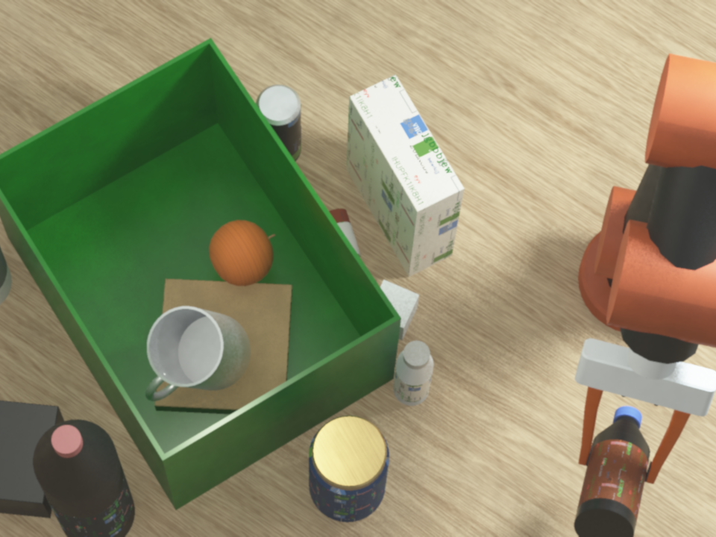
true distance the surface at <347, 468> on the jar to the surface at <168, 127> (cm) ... 50
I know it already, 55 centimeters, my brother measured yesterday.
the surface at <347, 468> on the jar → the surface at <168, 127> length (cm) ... 55
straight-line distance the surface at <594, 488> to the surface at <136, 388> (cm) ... 64
